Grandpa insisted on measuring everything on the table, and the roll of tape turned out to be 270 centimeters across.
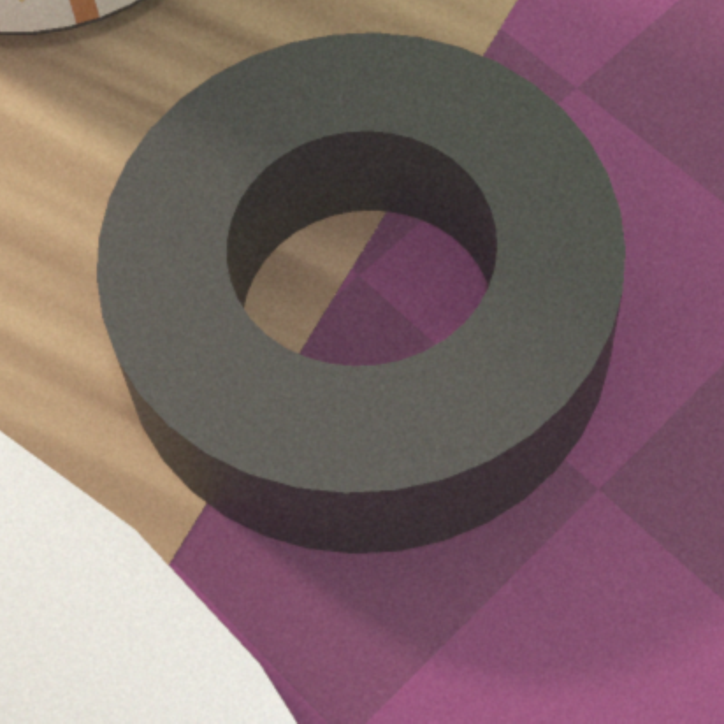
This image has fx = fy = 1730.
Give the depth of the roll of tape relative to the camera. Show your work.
270 centimeters can't be right, so I'll go by the picture.
Actual span ≈ 6.1 cm
Edge pixels: (126, 379), (615, 201)
Span in pixels = √((615 − 126)² + (379 − 201)²) = 520 px
Distance from the camera = focal length × actual span / span in pixels = 1730 × 6.1 / 520 = 20.3 cm
